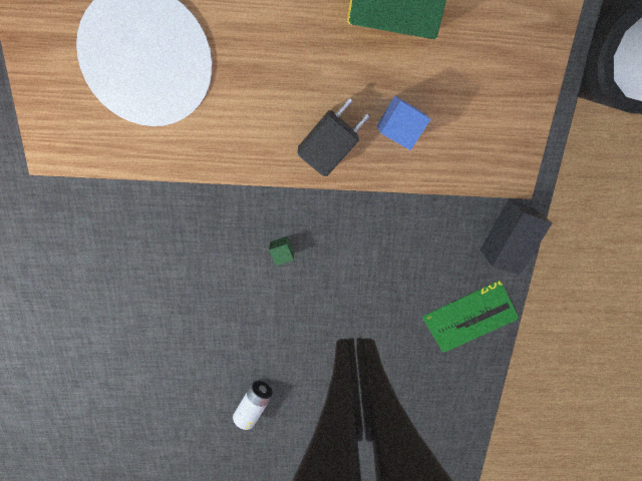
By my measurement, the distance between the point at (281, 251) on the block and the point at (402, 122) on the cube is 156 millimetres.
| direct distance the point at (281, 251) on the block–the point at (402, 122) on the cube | 156 millimetres |
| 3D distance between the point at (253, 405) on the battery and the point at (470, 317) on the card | 247 millimetres |
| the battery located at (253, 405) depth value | 504 millimetres |
